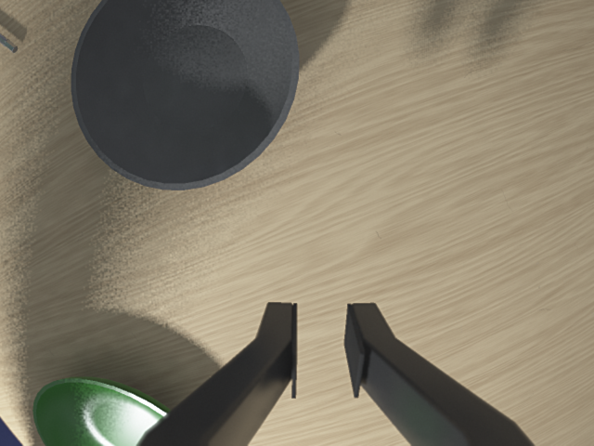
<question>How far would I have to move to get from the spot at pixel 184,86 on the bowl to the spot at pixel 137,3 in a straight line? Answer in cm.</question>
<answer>approx. 5 centimeters</answer>
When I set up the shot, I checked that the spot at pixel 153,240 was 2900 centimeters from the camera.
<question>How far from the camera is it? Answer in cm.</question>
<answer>I think there's been a mix-up: it looks like 20 centimeters, not 2900 centimeters.</answer>
